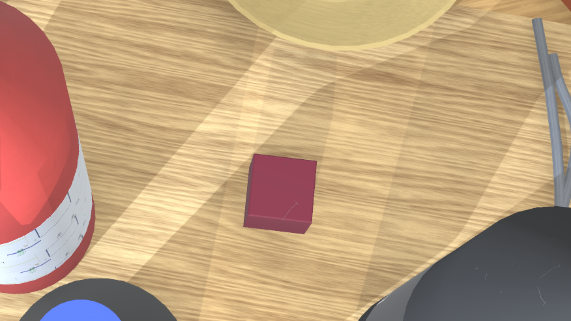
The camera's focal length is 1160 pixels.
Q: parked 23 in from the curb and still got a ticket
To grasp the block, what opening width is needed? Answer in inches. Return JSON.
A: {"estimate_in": 1.4}
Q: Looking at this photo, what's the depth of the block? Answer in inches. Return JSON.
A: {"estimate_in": 25}
